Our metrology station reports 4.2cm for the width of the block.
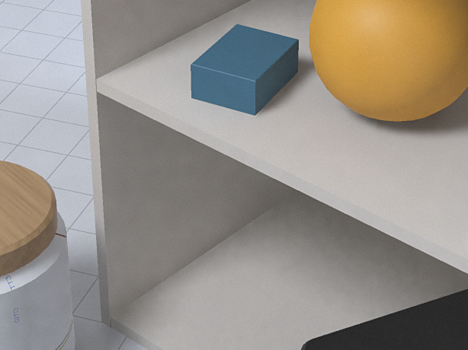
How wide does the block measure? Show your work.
Physical size: about 4.2 cm, as given
No estimate is needed, so the answer is 4.2 cm.
